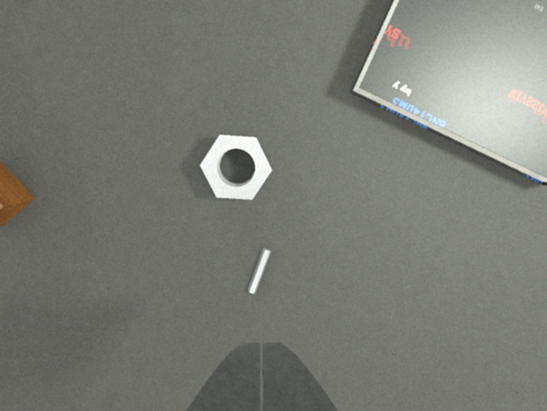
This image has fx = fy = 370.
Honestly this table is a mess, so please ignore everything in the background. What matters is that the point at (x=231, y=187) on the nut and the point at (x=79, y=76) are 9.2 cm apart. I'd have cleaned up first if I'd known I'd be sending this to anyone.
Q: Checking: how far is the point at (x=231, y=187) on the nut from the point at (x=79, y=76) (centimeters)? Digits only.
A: 9.2
